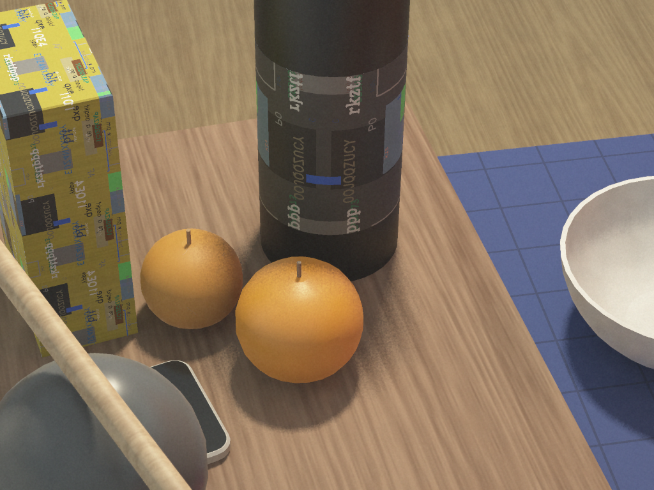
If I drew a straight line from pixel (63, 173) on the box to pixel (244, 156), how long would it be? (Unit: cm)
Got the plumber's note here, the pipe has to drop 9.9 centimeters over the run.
24.1 centimeters
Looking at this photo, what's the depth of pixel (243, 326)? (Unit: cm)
83.4 centimeters
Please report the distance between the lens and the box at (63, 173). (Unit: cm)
79.6 centimeters
